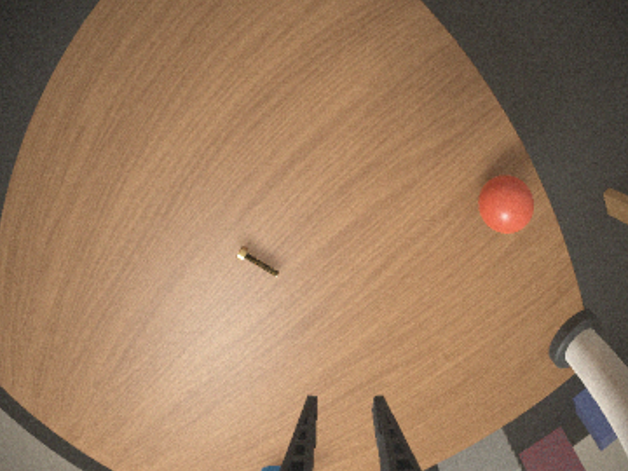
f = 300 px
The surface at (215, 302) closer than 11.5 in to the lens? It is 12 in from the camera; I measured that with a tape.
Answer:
No
